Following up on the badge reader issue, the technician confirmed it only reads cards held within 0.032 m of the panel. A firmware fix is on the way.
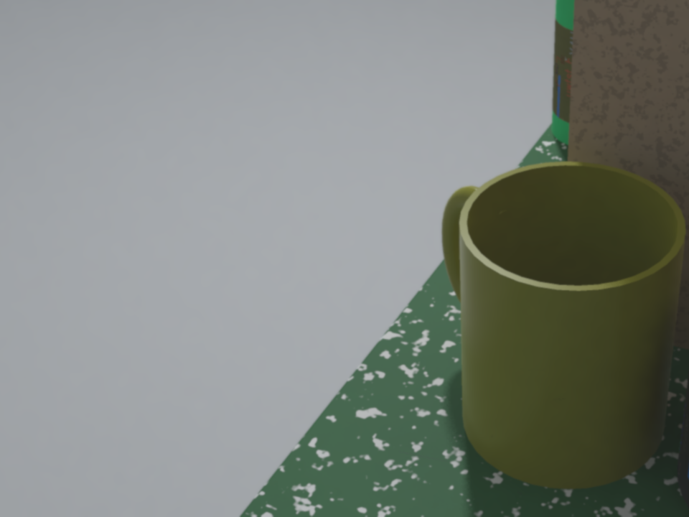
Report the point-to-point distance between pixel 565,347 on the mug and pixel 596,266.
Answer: Approx. 0.089 m.
